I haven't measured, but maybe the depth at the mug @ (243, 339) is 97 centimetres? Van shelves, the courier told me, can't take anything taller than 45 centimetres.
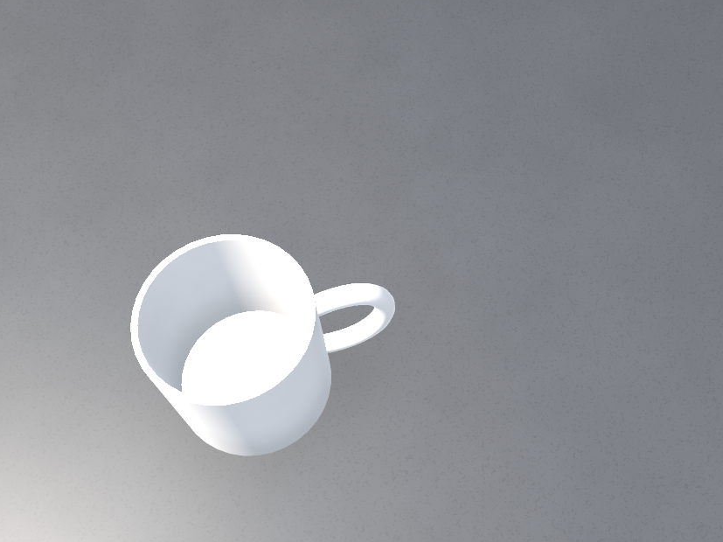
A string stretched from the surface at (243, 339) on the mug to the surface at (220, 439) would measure 6.4 centimetres.
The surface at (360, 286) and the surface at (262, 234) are 11.4 centimetres apart.
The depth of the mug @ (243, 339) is 43.5 centimetres.
